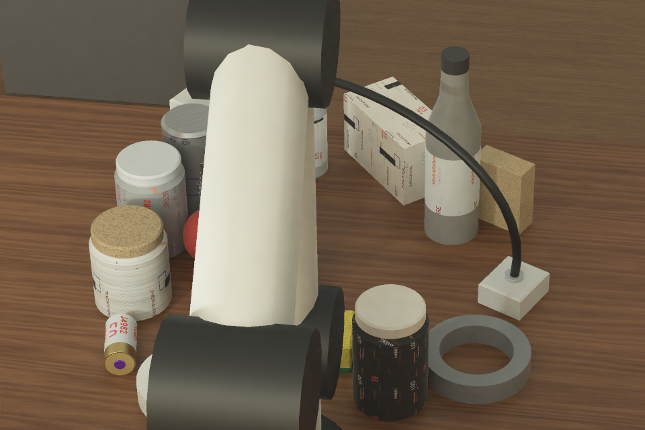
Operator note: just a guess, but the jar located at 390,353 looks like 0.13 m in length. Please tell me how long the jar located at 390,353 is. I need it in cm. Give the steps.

Distance from the camera ≈ 204.8 cm
Edges: (390, 284), (390, 420)
Span in the image = 420 − 284 = 136 px
Focal length ≈ 2080 px
Actual span = distance from the camera × span in the image / focal length = 204.8 × 136 / 2080 = 13.4 cm
